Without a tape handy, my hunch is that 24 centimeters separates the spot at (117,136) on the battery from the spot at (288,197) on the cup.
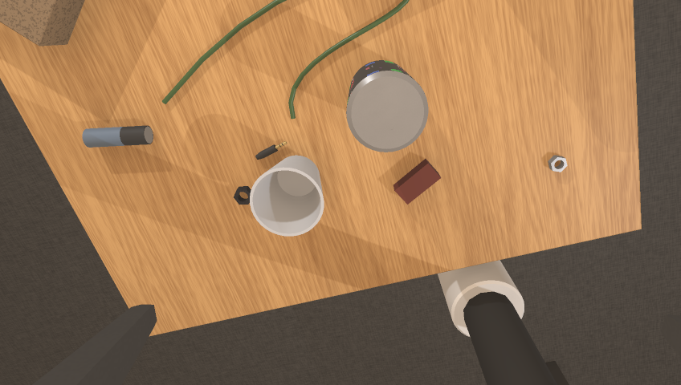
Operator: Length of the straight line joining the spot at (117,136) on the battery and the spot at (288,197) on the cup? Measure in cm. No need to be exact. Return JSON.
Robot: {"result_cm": 20}
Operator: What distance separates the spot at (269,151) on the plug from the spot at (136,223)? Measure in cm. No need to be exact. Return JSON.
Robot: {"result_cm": 20}
